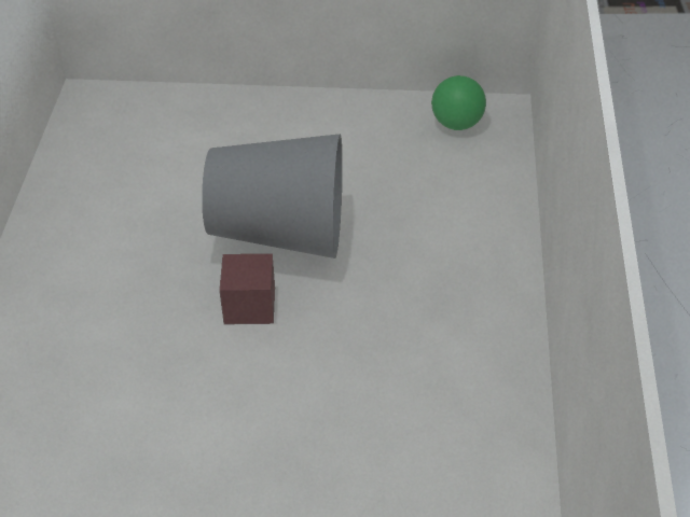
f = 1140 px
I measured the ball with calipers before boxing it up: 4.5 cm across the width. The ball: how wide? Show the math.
Real size ≈ 4.5 cm (given)
There's nothing to calculate: the width is 4.5 cm.
